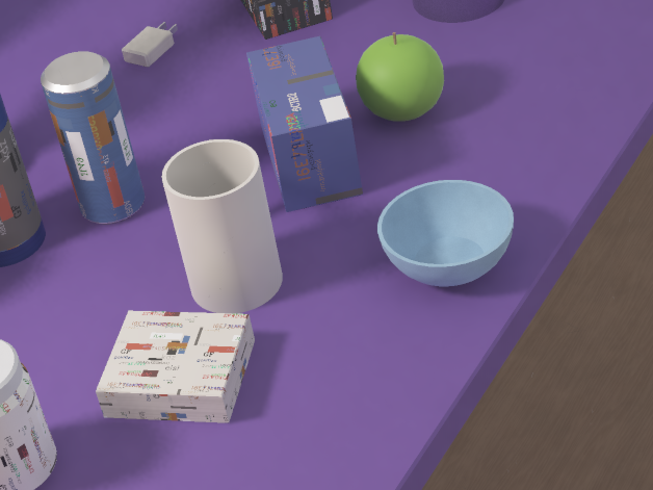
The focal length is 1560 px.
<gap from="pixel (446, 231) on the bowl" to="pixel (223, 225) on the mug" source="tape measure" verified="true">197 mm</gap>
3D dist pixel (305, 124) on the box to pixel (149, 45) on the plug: 313 mm
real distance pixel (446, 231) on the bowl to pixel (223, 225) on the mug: 197 mm
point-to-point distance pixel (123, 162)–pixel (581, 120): 403 mm
